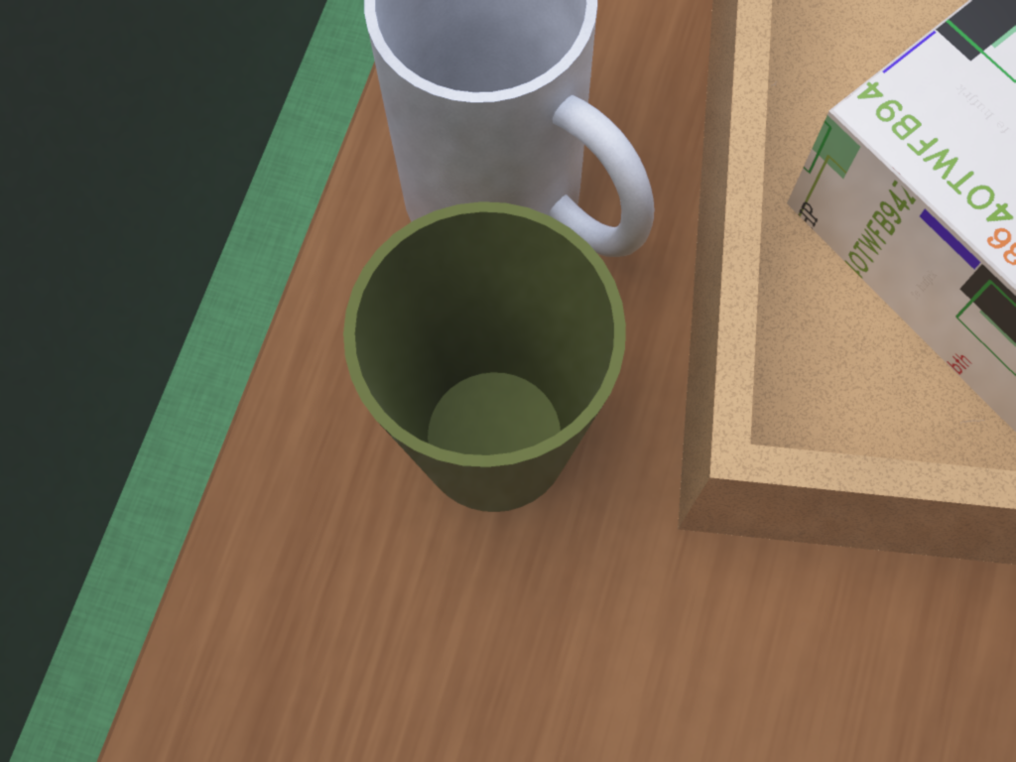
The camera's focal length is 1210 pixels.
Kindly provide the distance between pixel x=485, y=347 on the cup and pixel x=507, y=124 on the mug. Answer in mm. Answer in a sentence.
The distance from pixel x=485, y=347 on the cup to pixel x=507, y=124 on the mug is 86 millimetres.
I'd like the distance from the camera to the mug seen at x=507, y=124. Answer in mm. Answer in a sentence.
The camera is separated from the mug seen at x=507, y=124 by 344 millimetres.
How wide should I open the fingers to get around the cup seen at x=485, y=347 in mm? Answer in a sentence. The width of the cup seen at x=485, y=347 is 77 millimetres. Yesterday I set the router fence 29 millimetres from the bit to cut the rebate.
In reality, the cup seen at x=485, y=347 is 77 millimetres wide.
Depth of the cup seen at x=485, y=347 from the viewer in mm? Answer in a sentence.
The distance from the camera to the cup seen at x=485, y=347 is 421 millimetres.
